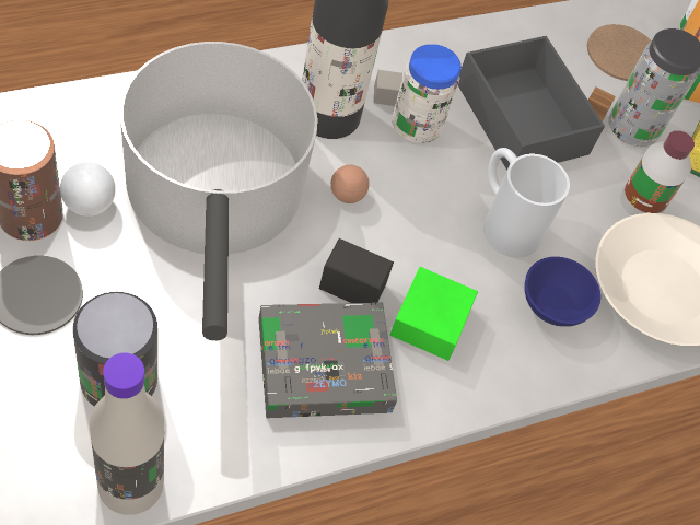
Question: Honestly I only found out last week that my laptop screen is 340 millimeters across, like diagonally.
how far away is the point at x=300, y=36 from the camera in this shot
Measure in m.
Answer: 2.354 metres, roughly.

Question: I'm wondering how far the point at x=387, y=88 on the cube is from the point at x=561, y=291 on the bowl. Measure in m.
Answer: About 0.315 metres.

